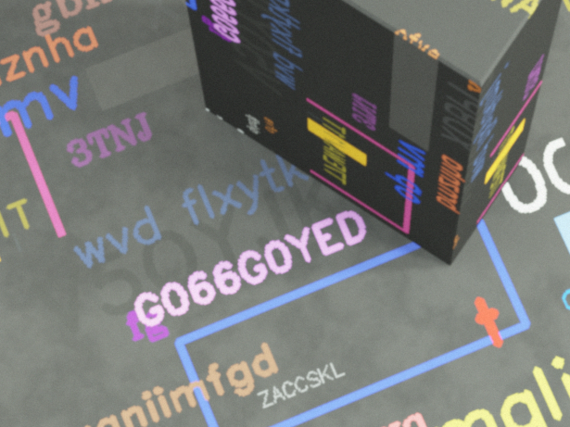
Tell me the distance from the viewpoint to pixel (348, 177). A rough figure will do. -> roughly 68 cm
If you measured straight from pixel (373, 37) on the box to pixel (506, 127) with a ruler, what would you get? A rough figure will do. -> roughly 8 cm
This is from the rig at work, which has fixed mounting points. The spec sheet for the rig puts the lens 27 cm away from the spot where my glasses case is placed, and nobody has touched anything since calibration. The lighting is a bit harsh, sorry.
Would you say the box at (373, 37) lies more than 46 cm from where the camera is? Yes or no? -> yes
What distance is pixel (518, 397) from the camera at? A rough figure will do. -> roughly 68 cm
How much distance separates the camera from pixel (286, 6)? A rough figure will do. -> roughly 57 cm
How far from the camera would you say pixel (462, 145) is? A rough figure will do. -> roughly 58 cm
